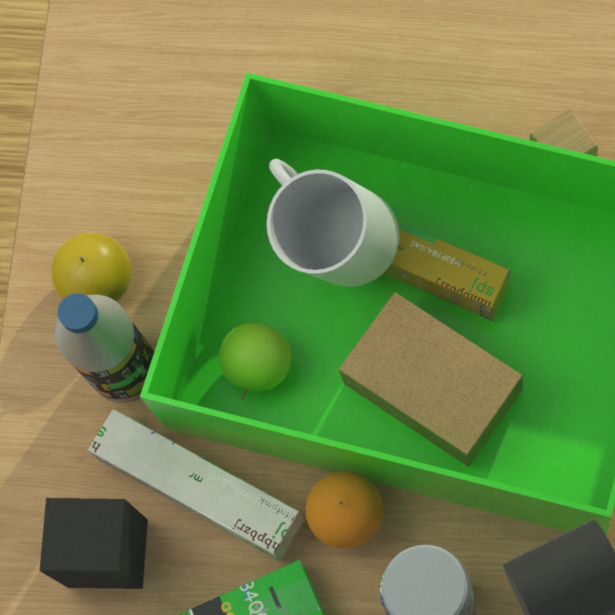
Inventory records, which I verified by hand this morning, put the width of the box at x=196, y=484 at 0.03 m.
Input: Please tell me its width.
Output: 0.03 m
